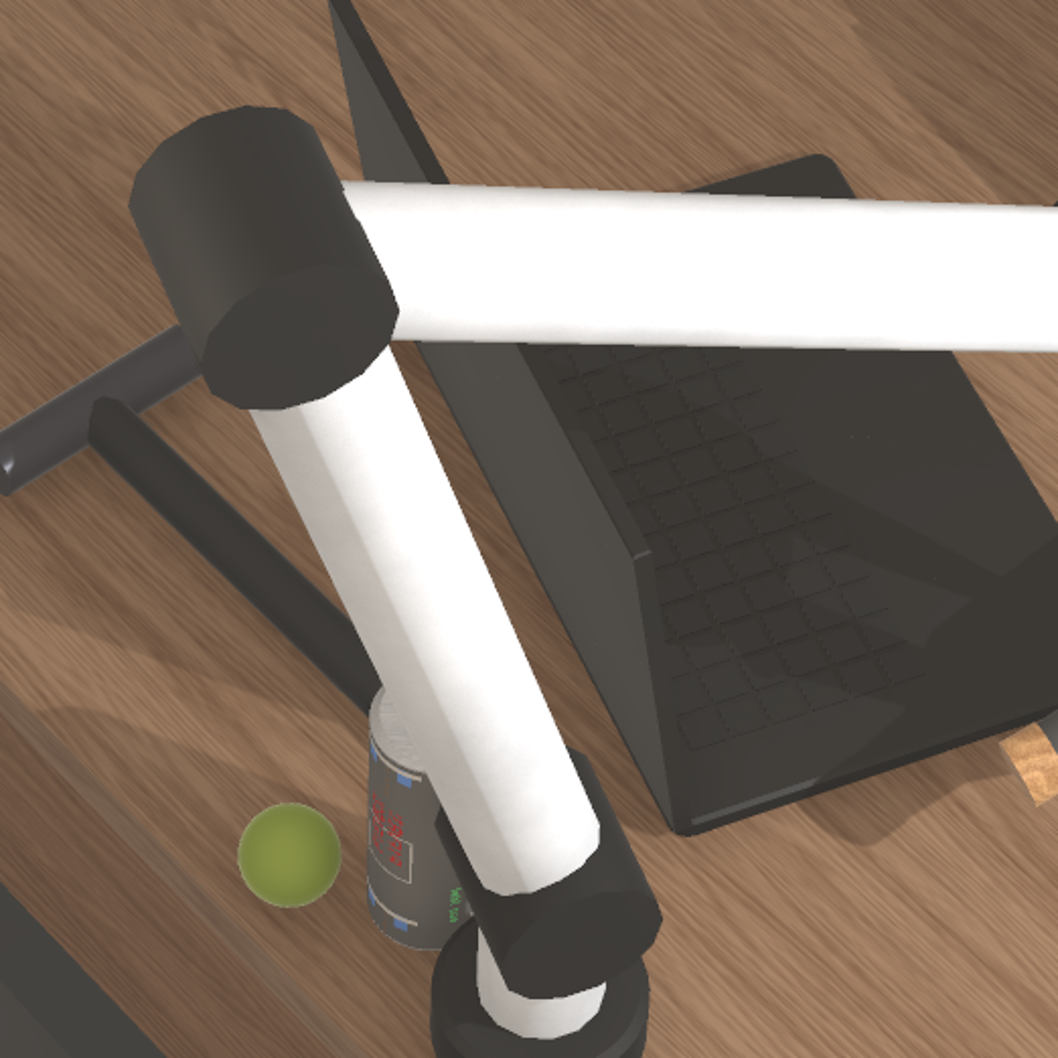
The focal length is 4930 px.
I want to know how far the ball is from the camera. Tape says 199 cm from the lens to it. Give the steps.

Distance ≈ 199.0 cm (from the question)
So the depth is 199.0 cm.
